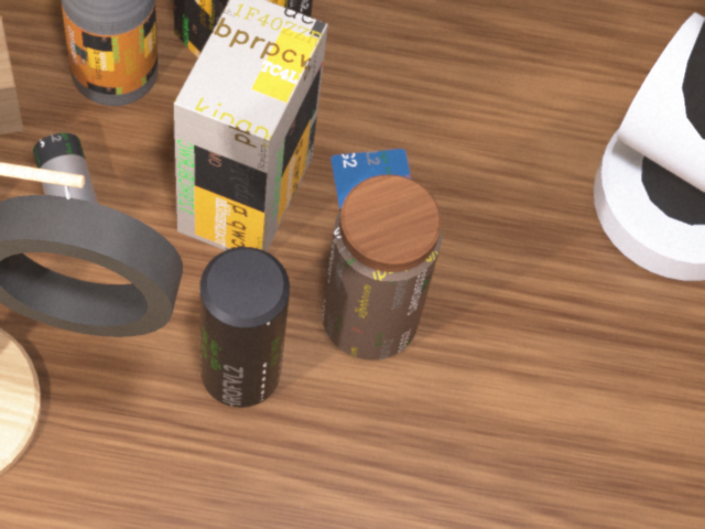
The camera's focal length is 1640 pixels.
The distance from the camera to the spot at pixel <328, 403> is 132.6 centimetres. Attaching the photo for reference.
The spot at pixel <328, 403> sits 132.6 centimetres from the camera.
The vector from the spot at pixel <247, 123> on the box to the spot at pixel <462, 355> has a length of 28.8 centimetres.
